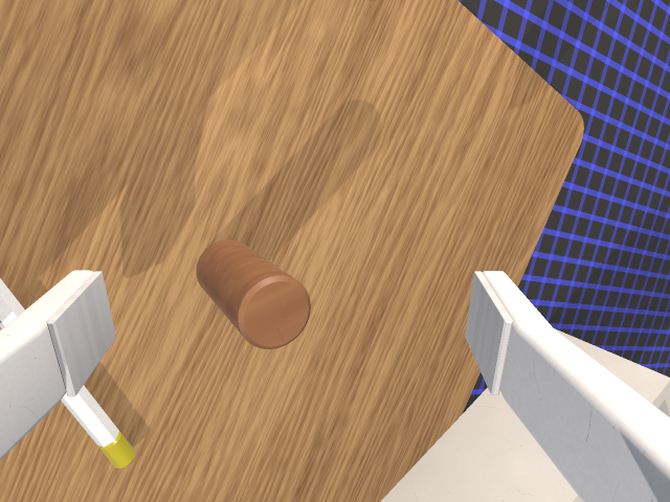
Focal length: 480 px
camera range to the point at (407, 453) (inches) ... 9.5
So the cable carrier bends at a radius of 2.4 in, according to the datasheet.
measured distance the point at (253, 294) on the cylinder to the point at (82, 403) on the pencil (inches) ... 2.9
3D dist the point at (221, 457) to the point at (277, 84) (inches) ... 5.6
